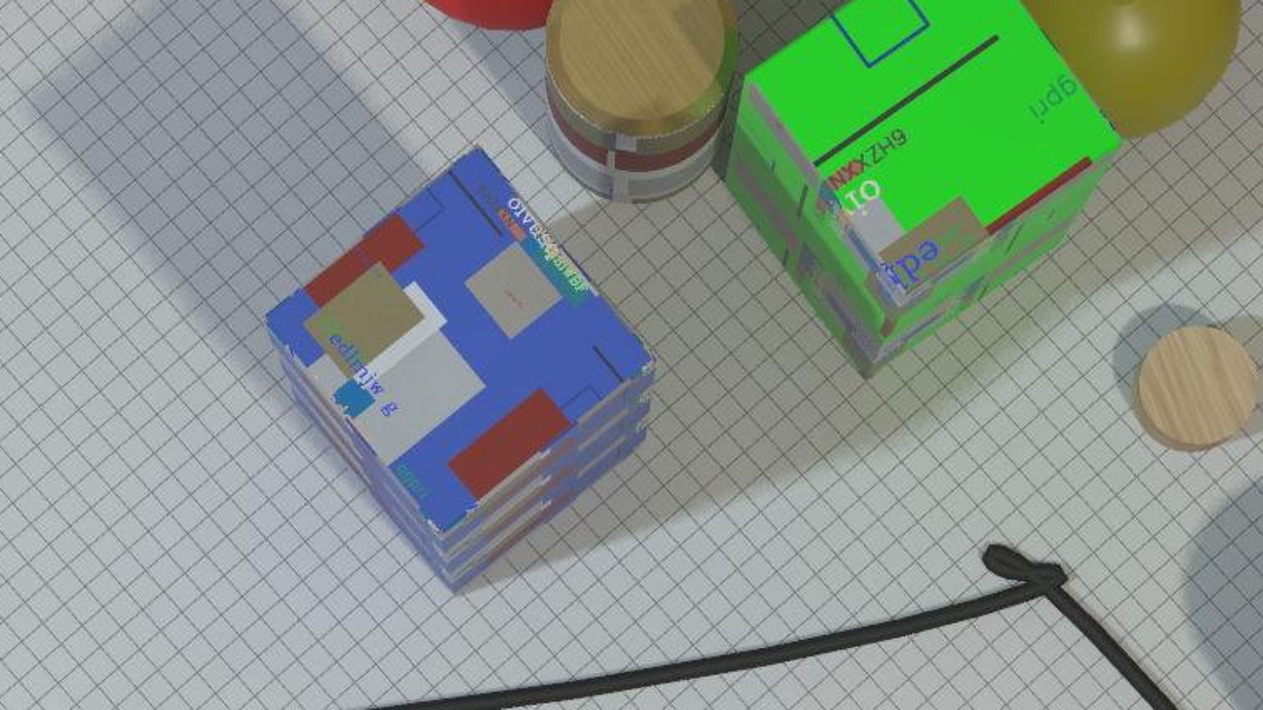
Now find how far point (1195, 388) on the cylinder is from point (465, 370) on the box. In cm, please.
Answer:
Roughly 28 cm.
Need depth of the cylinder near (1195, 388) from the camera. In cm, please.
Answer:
162 cm or so.
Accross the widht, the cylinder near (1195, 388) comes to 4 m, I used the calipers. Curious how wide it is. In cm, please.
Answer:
I think there's been a mix-up: it looks like 4 cm, not 4 m.
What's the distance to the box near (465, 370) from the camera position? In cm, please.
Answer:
About 144 cm.
